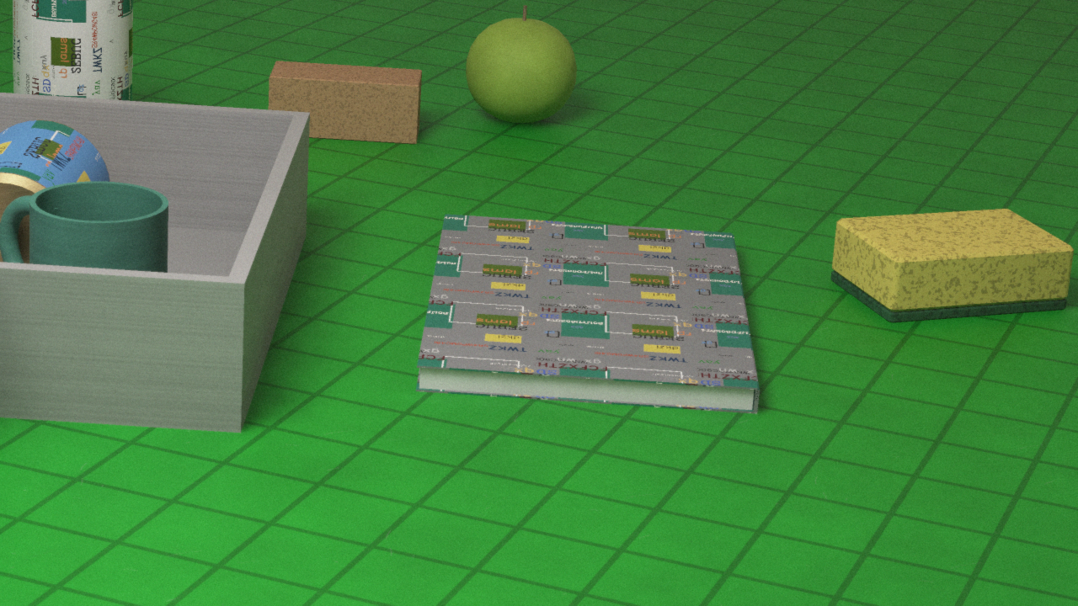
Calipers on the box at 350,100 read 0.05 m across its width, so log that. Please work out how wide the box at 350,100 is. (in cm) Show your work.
Real span = 5.0 cm (as stated)
So the width is 5.0 cm.
